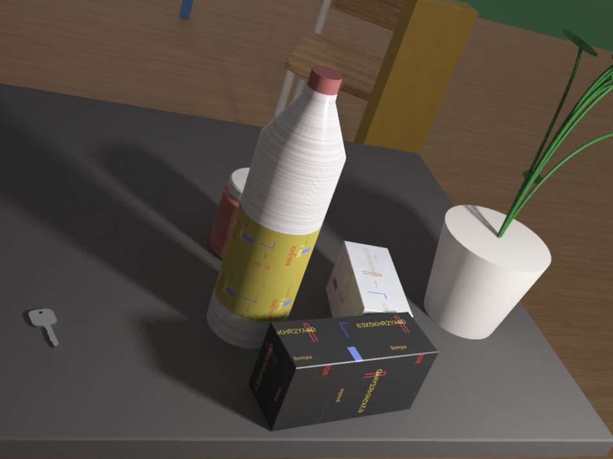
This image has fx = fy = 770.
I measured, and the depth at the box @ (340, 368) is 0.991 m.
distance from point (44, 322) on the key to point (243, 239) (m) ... 0.291
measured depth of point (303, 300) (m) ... 1.272
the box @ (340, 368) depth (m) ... 0.991
